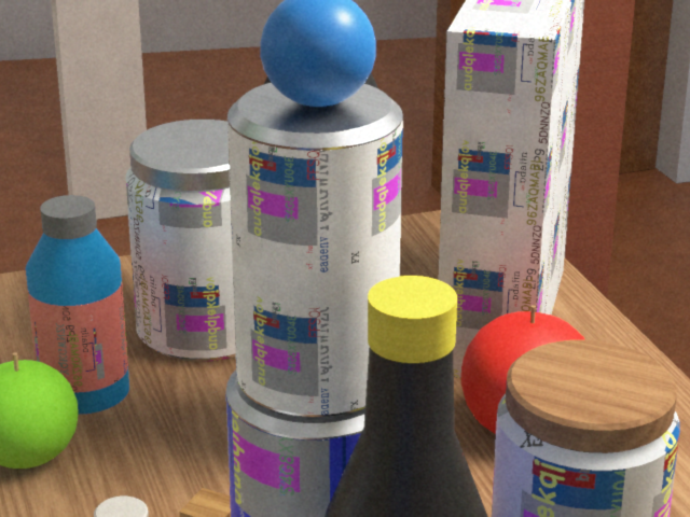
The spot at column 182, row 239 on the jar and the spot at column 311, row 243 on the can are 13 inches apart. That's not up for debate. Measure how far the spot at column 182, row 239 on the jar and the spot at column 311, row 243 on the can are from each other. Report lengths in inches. 13 inches
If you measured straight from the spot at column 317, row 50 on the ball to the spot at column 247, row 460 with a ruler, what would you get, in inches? 7 inches
